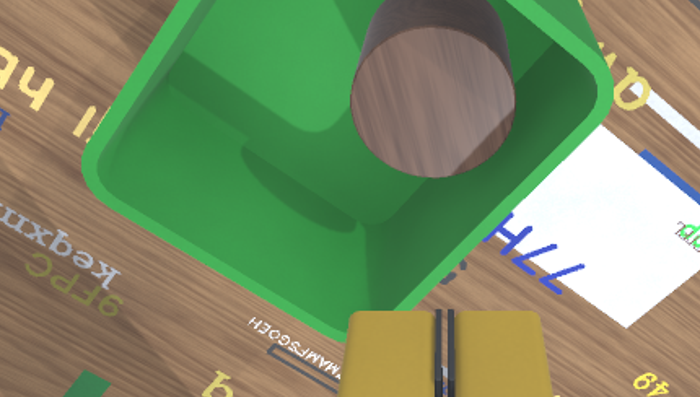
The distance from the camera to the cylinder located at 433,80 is 183 mm.
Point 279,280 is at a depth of 208 mm.
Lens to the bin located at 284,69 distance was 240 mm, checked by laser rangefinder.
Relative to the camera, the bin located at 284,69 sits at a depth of 240 mm.
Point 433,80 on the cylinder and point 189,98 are 90 mm apart.
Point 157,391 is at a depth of 323 mm.
